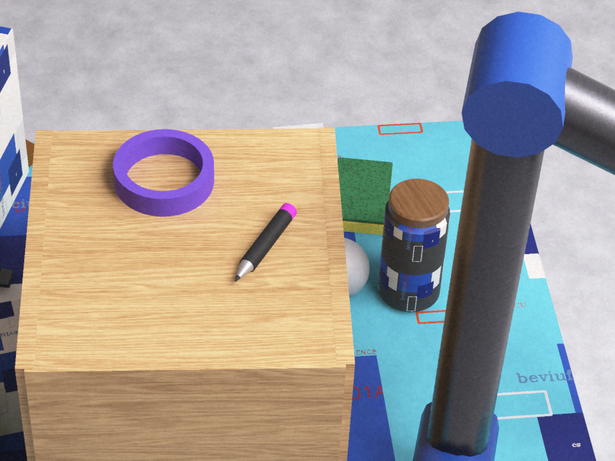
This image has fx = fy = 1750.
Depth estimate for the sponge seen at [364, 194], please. 2.1 m.
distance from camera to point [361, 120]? 3.12 m.
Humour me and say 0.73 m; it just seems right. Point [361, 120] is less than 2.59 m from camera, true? No.
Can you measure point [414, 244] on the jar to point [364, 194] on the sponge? 0.2 m.
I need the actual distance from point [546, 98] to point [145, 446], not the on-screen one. 0.53 m.
